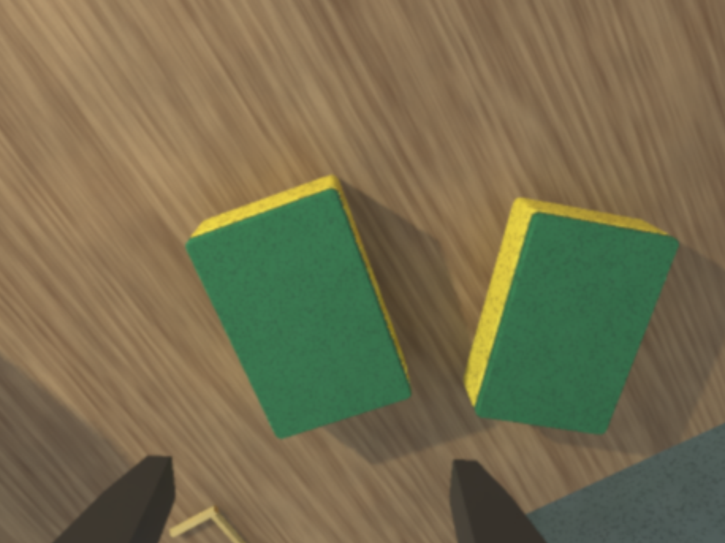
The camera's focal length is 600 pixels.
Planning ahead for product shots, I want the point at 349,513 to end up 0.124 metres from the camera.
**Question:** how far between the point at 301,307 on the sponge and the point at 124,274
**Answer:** 0.087 metres.

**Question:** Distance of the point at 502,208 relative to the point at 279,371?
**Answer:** 0.12 metres.

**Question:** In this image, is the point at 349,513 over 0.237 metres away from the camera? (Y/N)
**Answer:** Y.

